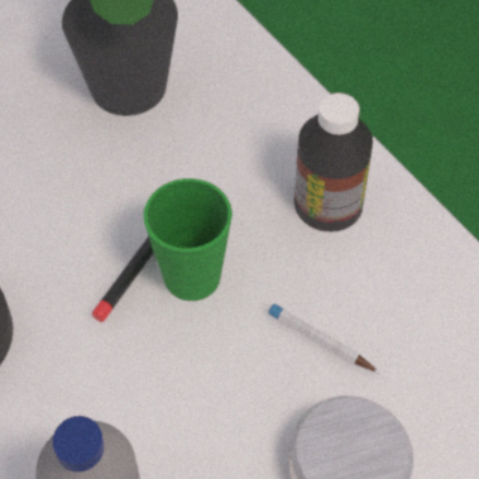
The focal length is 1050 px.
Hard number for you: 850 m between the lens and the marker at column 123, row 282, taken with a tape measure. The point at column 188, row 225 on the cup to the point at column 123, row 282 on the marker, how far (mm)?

Approximately 71 mm

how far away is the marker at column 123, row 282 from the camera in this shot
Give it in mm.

850 m can't be right. It looks like about 850 mm.

